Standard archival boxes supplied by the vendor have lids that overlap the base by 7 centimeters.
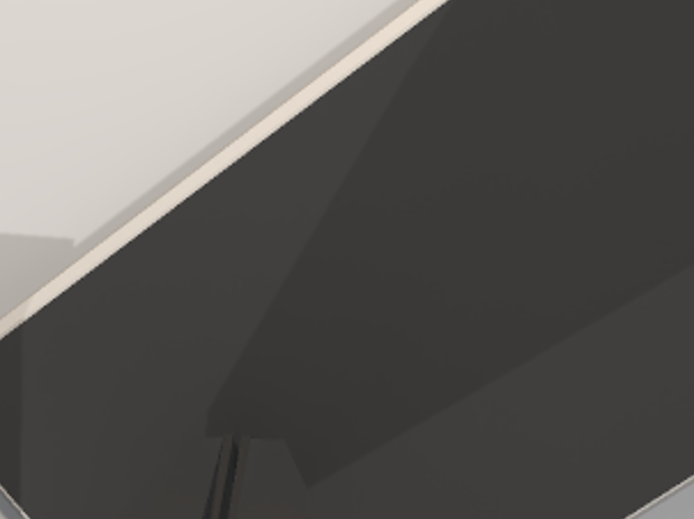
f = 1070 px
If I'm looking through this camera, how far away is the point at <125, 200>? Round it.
15 centimeters.
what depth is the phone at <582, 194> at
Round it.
Its depth is about 14 centimeters.
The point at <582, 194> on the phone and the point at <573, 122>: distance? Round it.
Looks like 1 centimeter.
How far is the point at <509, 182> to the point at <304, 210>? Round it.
Estimated: 3 centimeters.
